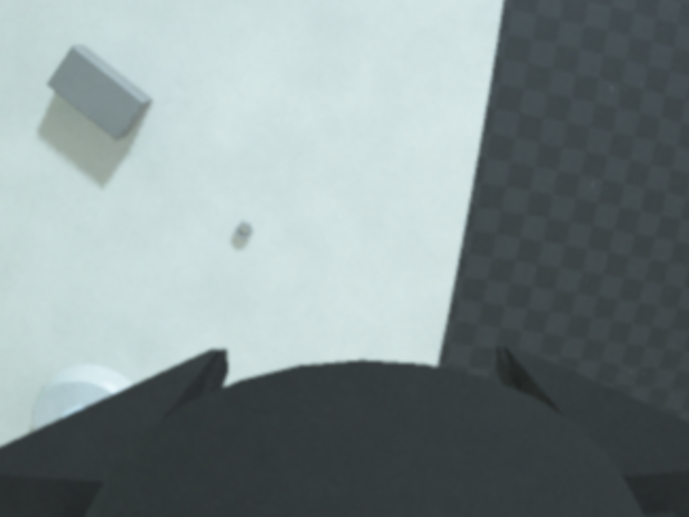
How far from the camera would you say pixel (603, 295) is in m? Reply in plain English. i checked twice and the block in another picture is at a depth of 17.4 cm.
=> I'd estimate 1.205m.
